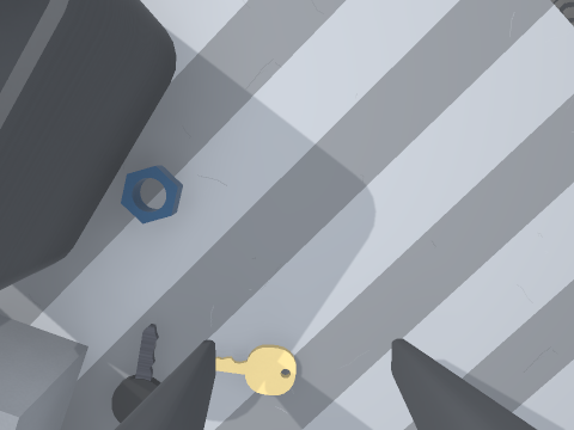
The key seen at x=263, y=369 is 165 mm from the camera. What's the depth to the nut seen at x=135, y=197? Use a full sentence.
The depth of the nut seen at x=135, y=197 is 153 mm.
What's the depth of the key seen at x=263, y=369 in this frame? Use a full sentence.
The camera is separated from the key seen at x=263, y=369 by 165 mm.
